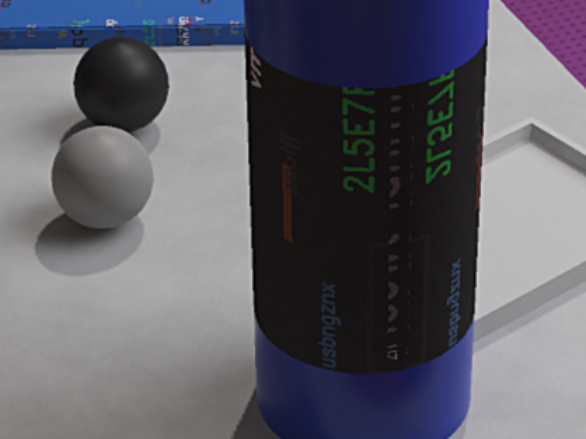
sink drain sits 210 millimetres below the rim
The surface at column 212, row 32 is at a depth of 930 millimetres.
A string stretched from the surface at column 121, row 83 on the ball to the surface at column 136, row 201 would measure 68 millimetres.
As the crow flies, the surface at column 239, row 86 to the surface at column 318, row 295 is 253 millimetres.
